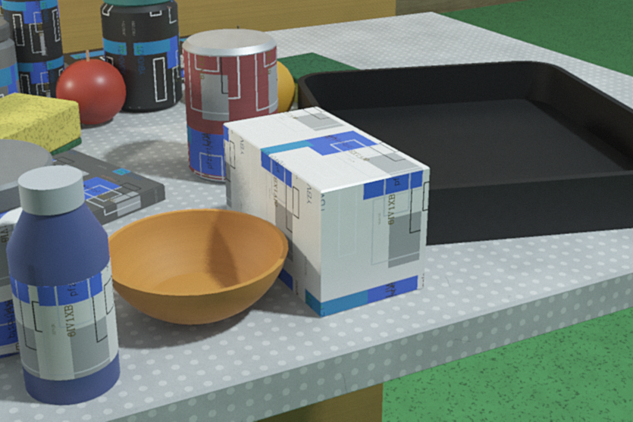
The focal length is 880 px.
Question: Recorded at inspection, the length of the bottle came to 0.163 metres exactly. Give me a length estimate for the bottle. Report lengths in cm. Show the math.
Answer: Actual size ~ 16.3 cm (your figure)
There's nothing to calculate: the length is 16.3 cm.
